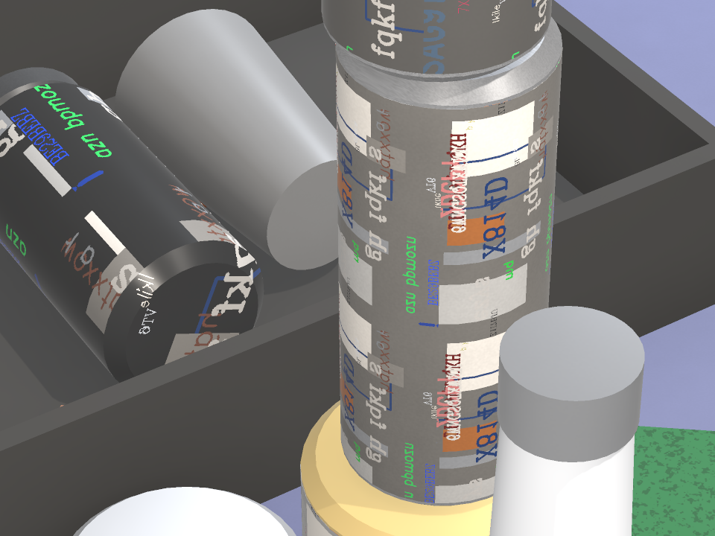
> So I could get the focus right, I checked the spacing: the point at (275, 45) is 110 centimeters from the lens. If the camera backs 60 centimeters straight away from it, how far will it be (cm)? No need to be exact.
170 centimeters
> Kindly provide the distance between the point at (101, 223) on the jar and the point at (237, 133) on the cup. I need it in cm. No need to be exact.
7 centimeters
